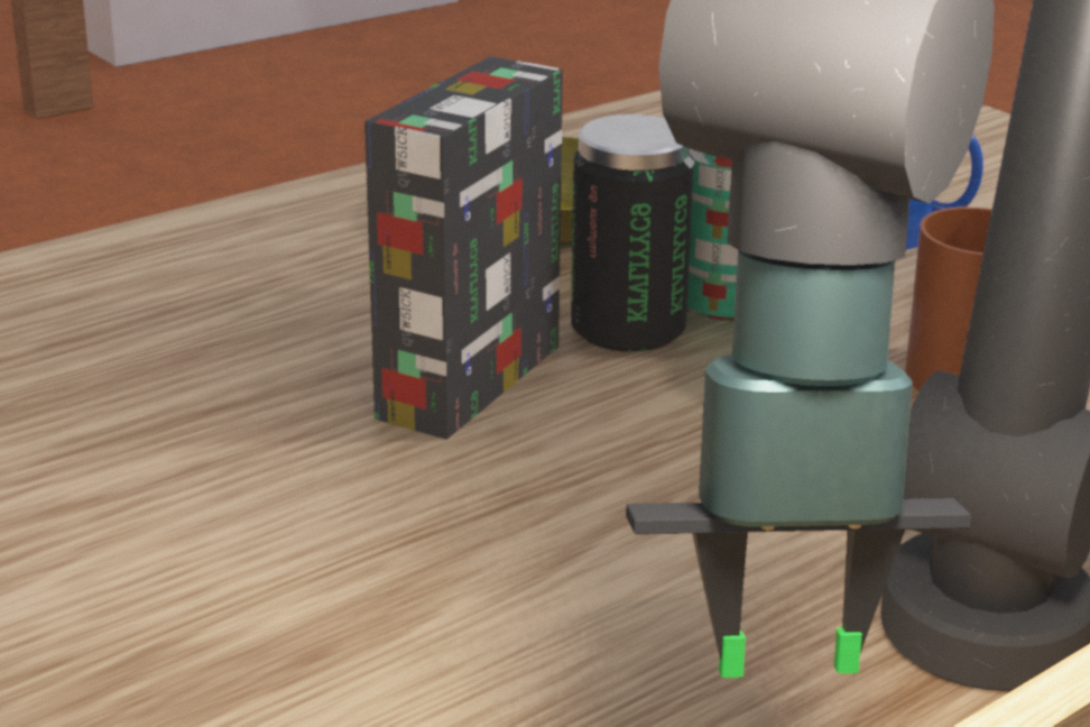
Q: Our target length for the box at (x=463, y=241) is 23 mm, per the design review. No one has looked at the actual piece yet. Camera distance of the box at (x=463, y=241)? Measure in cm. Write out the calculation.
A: True span ≈ 23.3 cm
Edge pixels: (463, 70), (463, 425)
Apparent span = 425 - 70 = 355 px
Focal length ≈ 1810 px
Distance = focal length × true span / apparent span = 1810 × 23.3 / 355 = 118.8 cm
